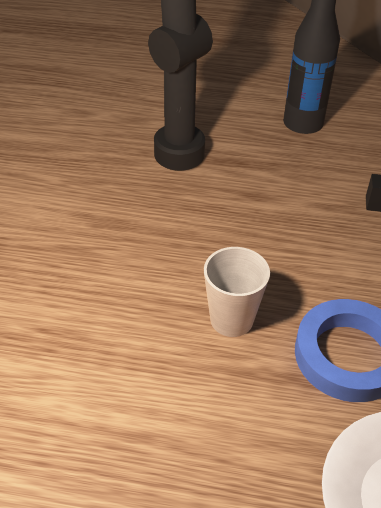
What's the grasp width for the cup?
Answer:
2.3 inches.
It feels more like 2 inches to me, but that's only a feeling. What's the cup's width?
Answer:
2.3 inches.
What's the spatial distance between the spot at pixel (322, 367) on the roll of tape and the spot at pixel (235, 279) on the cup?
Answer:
5.3 inches.
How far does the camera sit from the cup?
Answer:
29.7 inches.
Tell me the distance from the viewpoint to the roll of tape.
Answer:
27.4 inches.
